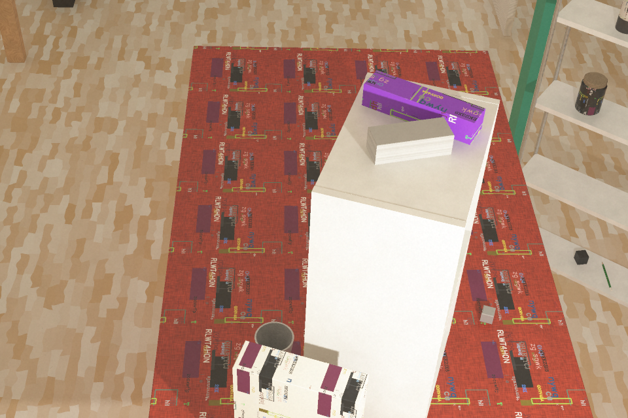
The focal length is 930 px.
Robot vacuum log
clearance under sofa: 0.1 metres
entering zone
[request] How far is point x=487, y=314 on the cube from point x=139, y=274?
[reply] roughly 1.6 metres
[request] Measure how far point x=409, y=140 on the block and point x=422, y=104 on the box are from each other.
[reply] roughly 0.08 metres
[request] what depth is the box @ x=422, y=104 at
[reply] roughly 1.35 metres
